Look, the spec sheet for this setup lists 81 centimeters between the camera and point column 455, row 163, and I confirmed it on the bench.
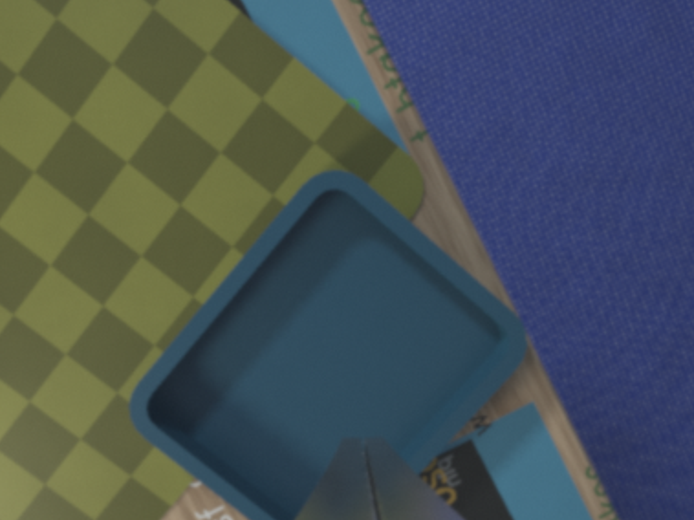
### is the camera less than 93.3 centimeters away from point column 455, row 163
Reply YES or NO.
YES.

